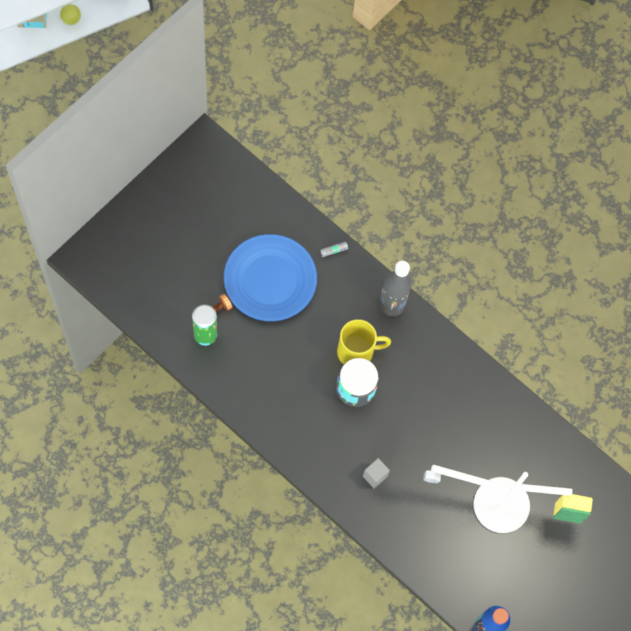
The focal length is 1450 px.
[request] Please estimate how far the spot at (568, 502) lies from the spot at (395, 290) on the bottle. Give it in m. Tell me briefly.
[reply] I'd say 0.6 m.
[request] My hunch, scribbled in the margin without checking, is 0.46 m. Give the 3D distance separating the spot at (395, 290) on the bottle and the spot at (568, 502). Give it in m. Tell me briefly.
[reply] I get 0.6 m.
